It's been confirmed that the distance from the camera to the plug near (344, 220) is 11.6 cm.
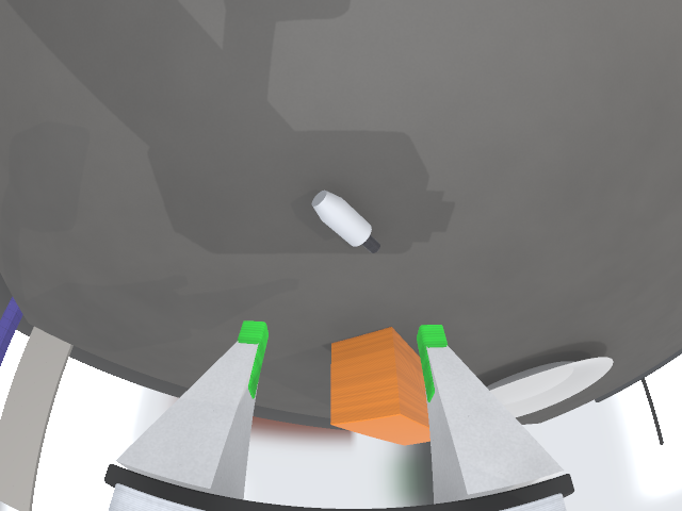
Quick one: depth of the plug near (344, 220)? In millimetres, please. The answer is 116 millimetres.
